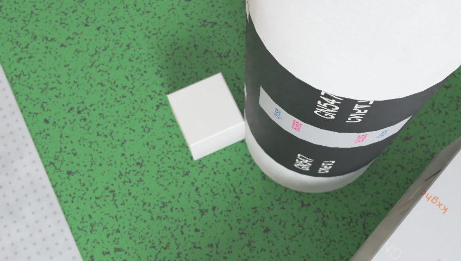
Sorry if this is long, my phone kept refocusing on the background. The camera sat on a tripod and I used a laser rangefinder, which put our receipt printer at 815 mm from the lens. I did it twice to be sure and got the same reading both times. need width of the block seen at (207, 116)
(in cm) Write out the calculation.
Distance from the camera ≈ 30.5 cm
Endpoints: (180, 127), (235, 103)
Span in the image = √((235 - 180)² + (127 - 103)²) = 60 px
Focal length ≈ 600 px
True span = distance from the camera · span in the image / focal length = 30.5 · 60 / 600 = 3.0 cm
